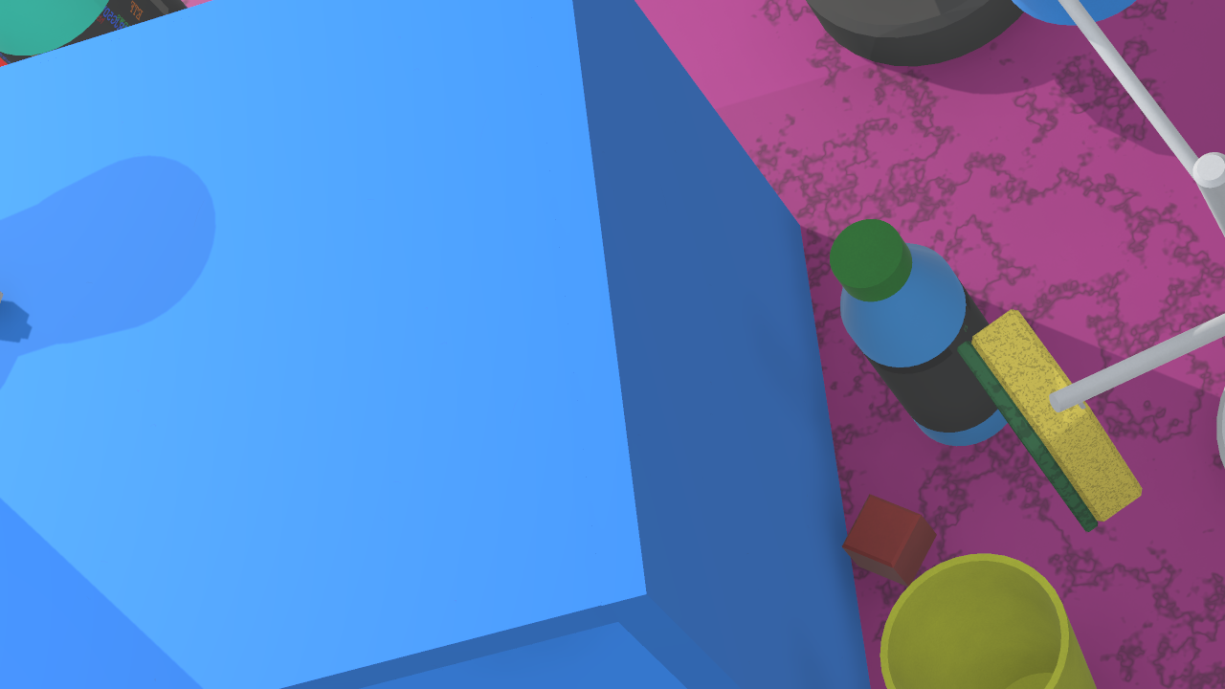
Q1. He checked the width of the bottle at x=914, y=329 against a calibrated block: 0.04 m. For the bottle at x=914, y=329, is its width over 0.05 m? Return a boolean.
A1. false

